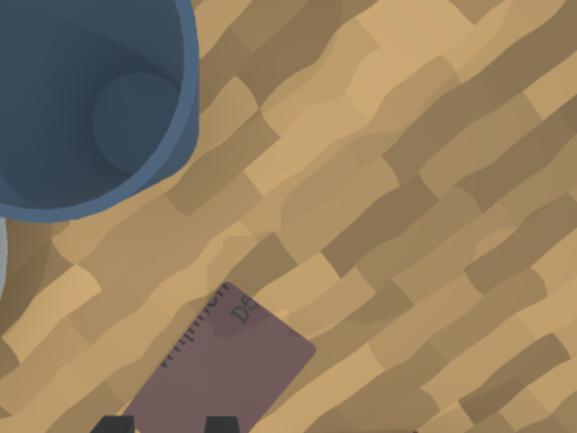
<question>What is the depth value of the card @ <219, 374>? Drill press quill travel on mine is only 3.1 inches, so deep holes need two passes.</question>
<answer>roughly 7.2 inches</answer>
